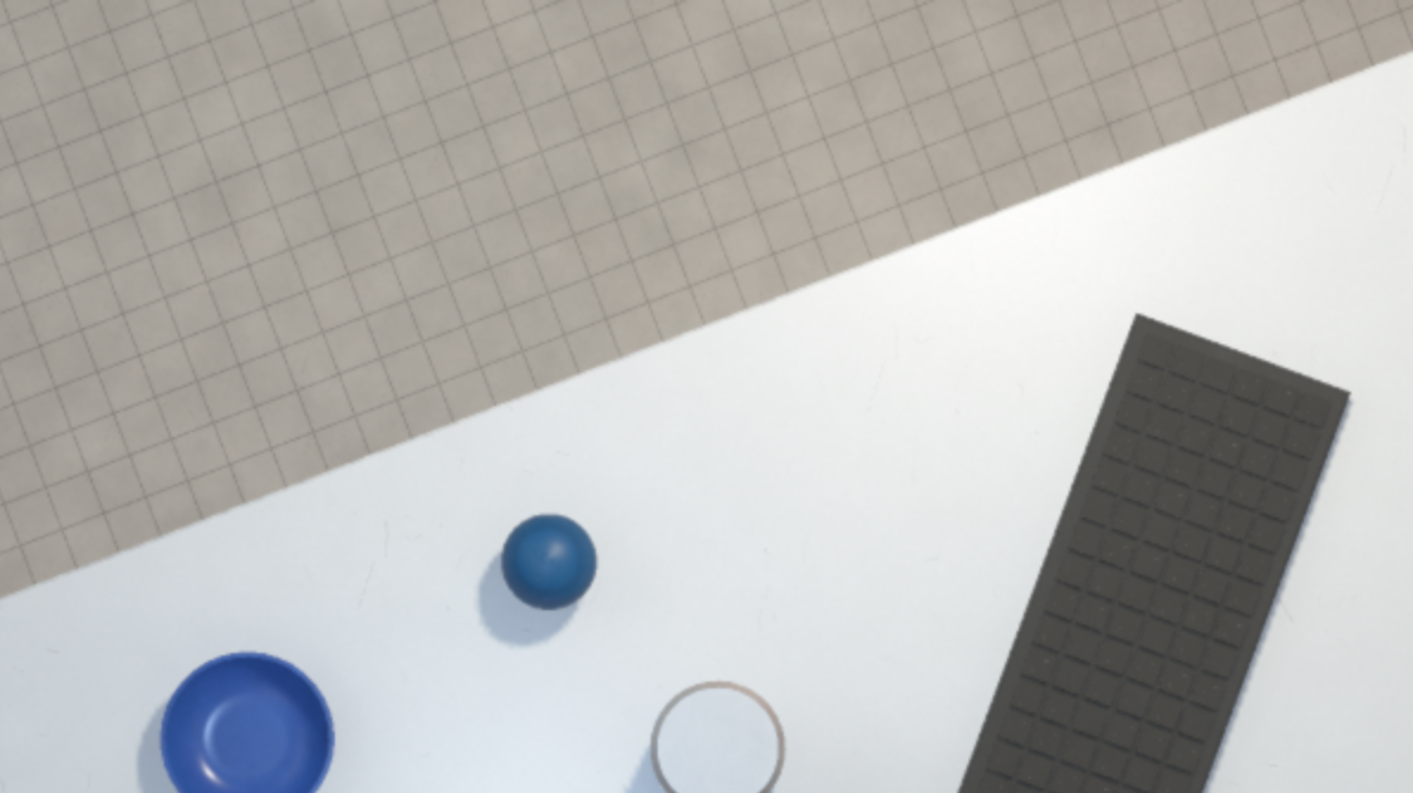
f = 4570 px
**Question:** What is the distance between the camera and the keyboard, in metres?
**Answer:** 2.59

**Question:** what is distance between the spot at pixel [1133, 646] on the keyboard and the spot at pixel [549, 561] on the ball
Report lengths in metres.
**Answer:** 0.34

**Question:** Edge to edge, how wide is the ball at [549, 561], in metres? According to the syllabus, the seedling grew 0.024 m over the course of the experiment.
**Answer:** 0.05

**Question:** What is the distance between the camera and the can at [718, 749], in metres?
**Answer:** 2.49

